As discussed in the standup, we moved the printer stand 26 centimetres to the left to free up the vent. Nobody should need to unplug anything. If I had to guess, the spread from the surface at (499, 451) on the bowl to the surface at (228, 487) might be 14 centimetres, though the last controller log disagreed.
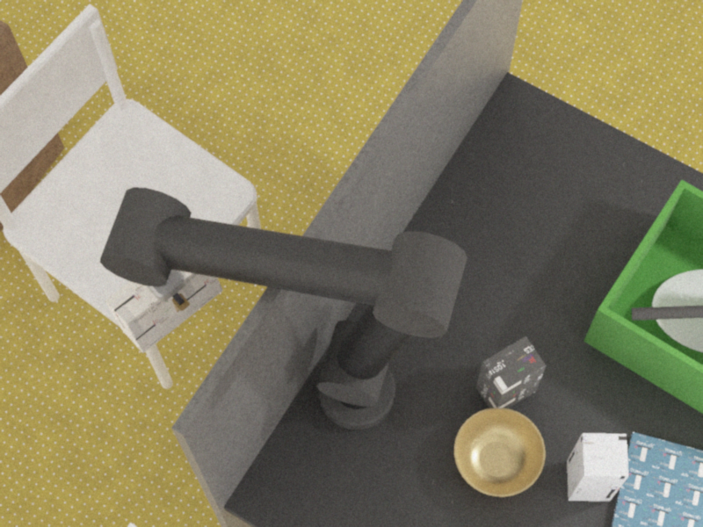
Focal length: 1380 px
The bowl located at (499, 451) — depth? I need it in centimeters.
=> 248
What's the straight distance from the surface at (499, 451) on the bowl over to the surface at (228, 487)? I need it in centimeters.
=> 49
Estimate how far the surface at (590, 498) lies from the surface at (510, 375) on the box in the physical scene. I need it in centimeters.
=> 27
